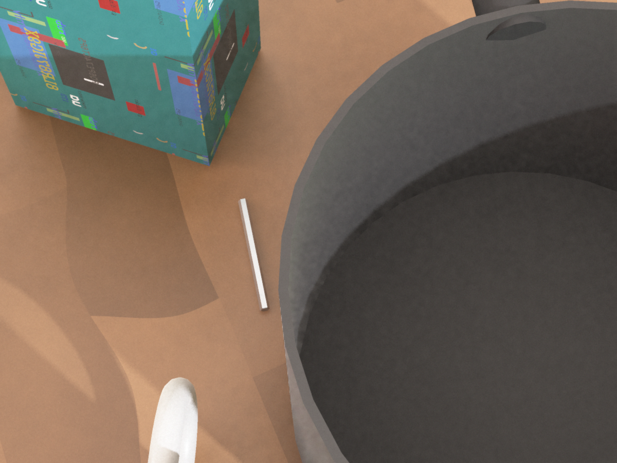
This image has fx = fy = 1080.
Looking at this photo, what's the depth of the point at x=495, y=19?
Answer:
0.355 meters
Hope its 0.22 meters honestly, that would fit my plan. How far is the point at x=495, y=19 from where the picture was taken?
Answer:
0.355 meters
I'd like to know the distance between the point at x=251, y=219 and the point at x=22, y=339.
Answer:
0.104 meters
